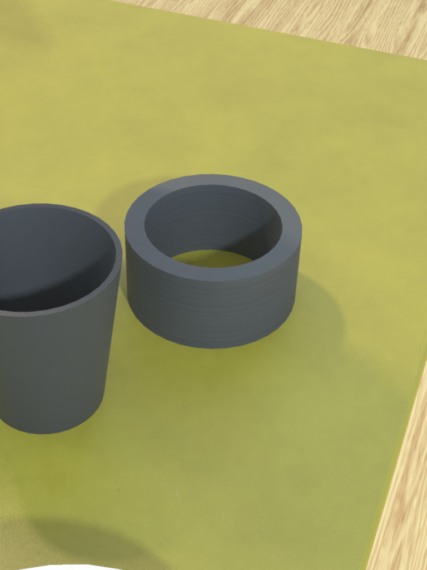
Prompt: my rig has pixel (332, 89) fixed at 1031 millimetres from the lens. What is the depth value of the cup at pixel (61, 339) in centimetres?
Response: 59.1 cm

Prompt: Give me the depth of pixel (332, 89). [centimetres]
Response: 103.1 cm

